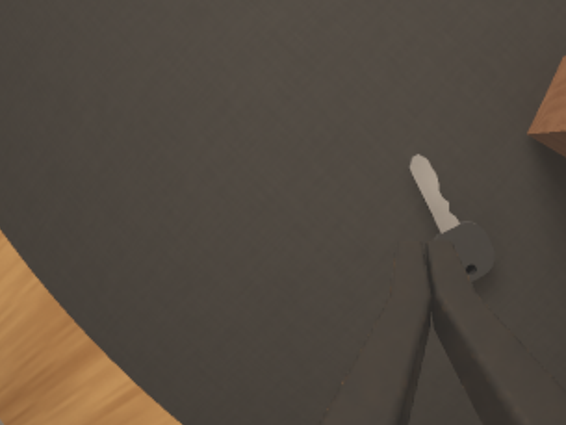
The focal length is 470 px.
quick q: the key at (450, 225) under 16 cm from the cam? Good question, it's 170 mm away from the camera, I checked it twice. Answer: Nope
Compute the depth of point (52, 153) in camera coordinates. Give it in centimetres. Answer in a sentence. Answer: The depth is 19.7 cm.
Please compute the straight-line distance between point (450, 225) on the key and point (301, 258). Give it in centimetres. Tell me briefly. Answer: 5.9 cm
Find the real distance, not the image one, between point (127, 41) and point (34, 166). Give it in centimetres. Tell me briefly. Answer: 7.2 cm
